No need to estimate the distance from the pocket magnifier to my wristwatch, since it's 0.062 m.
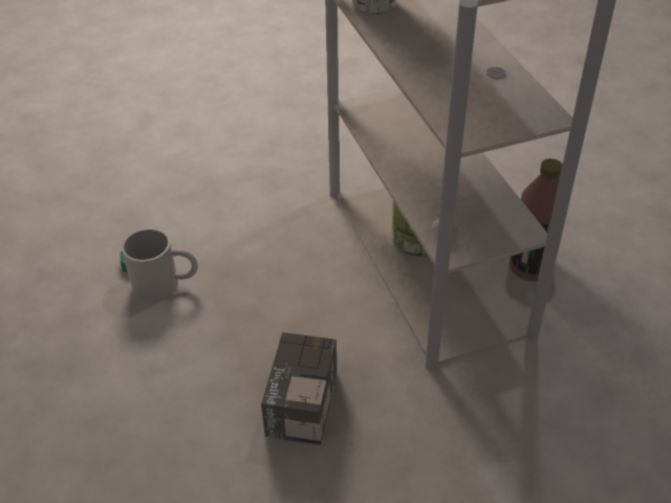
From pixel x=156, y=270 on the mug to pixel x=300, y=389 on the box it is 0.31 m.
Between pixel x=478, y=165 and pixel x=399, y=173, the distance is 0.113 m.
